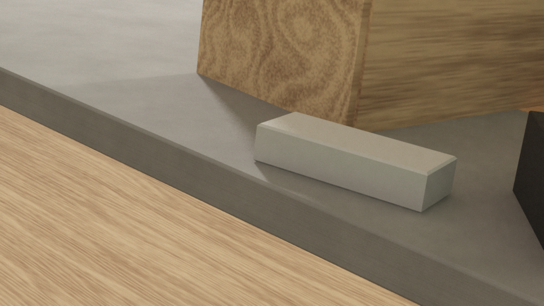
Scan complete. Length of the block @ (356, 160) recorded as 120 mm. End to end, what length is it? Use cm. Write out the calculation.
True size ≈ 12.0 cm (as stated)
There's nothing to calculate: the length is 12.0 cm.
